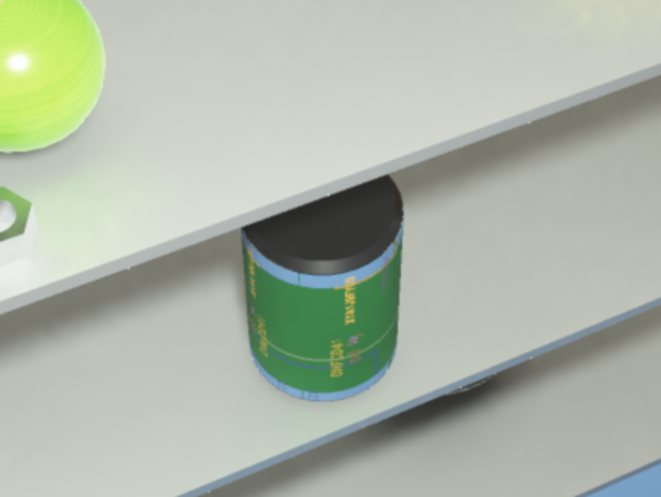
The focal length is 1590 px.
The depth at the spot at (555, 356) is 102.2 centimetres.
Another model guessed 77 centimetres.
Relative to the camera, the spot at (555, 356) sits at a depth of 102.2 centimetres.
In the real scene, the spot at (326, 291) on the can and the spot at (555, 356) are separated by 35.1 centimetres, point to point.
